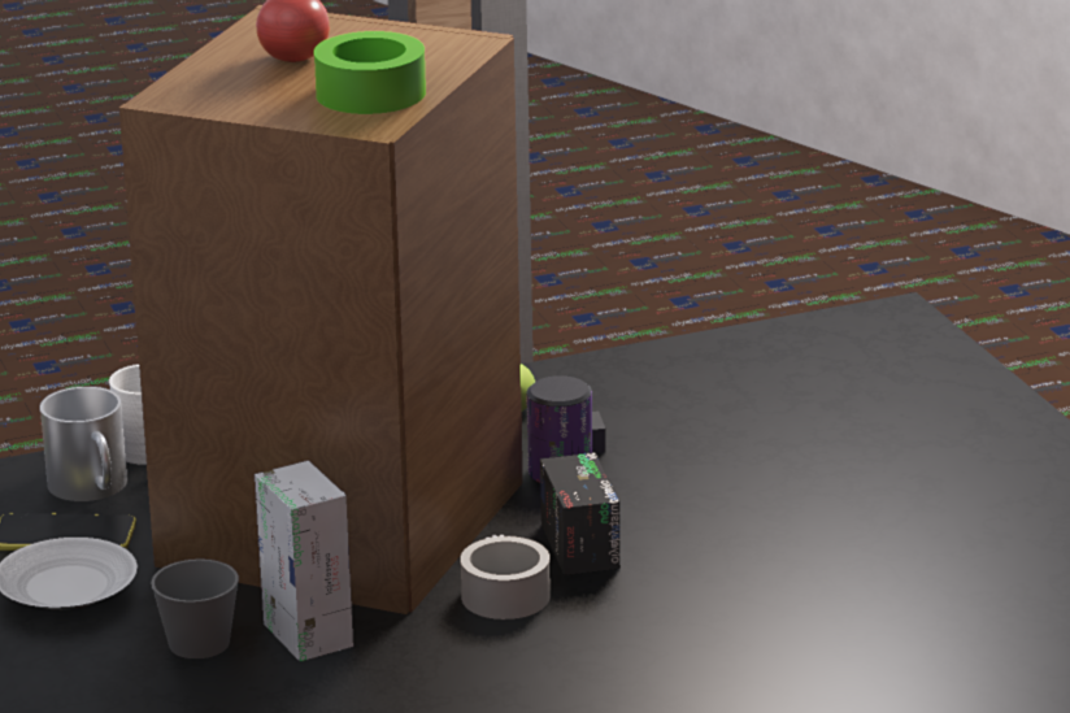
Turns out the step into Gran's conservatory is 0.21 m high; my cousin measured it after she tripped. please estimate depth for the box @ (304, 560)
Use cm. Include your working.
Physical size: about 20.2 cm
Edges: (299, 464), (310, 657)
Size in the image = sqrt((310 - 299)^2 + (657 - 464)^2) = 193 px
Focal length: about 3340 px
Distance = focal length * physical size / size in the image = 3340 * 20.2 / 193 = 349.6 cm
